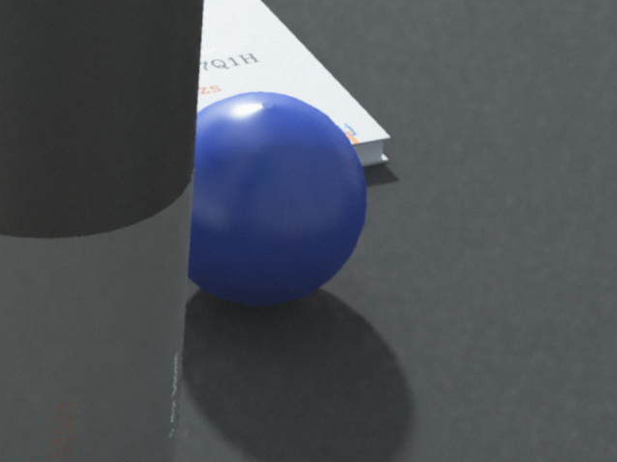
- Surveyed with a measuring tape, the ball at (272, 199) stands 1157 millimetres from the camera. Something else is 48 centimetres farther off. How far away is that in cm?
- Going by the figure you gave, it's 163.7 centimetres.
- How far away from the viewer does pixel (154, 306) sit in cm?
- Depth: 97 centimetres.
